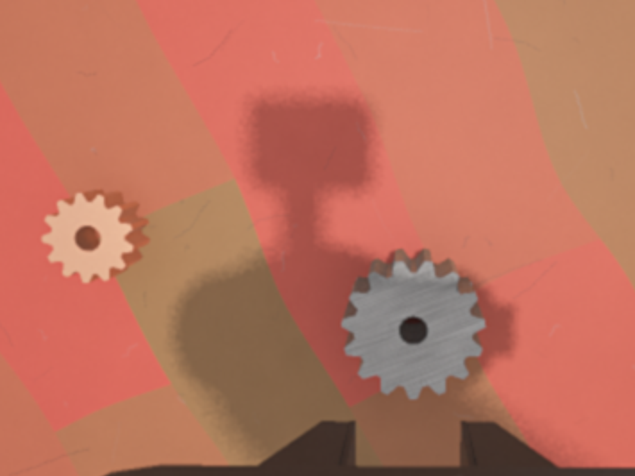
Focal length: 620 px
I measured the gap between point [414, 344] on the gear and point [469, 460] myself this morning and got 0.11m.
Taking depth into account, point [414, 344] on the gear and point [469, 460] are 0.11m apart.
